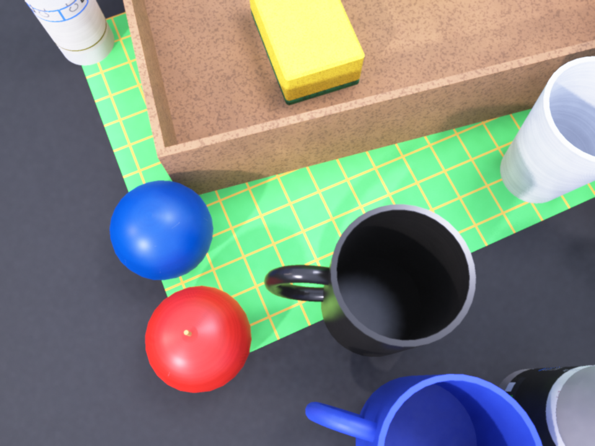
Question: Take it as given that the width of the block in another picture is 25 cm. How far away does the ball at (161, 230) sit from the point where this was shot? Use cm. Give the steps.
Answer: True size ≈ 6.4 cm
Opposite edges: (110, 230), (212, 230)
Size in the image = 212 - 110 = 102 px
Focal length ≈ 520 px
Distance = focal length × true size / size in the image = 520 × 6.4 / 102 = 32.6 cm
